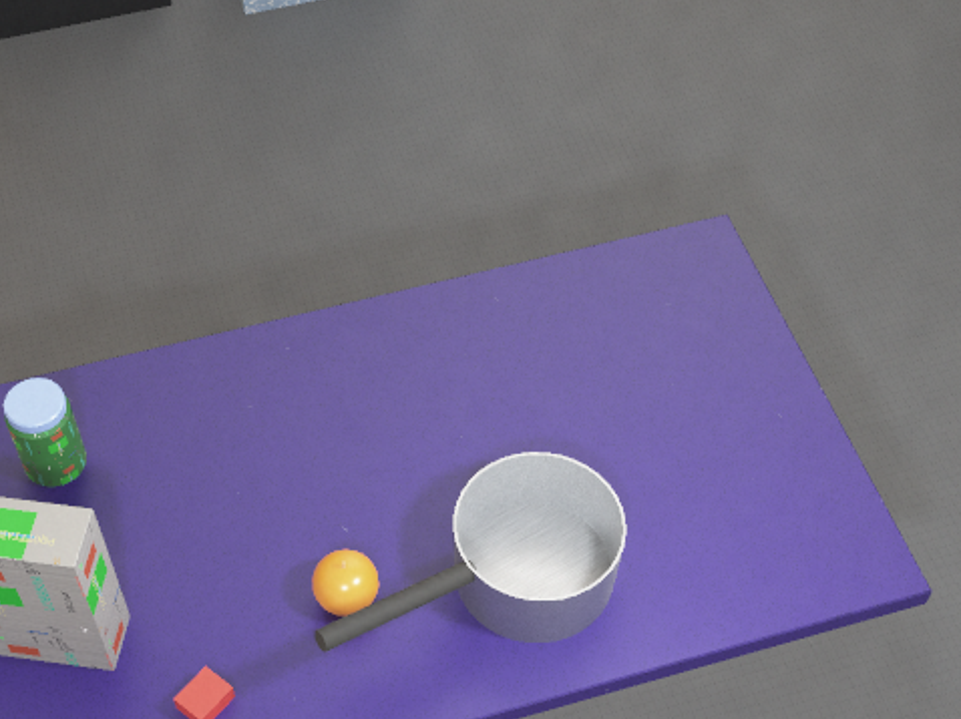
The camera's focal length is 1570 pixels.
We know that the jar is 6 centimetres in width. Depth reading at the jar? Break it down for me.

Physical size ≈ 6.0 cm (from the question)
Opposite edges: (14, 442), (76, 421)
Size in the image = √((76 − 14)² + (442 − 421)²) = 65 px
Distance = focal length × physical size ÷ size in the image = 1570 × 6.0 ÷ 65 = 144.9 cm
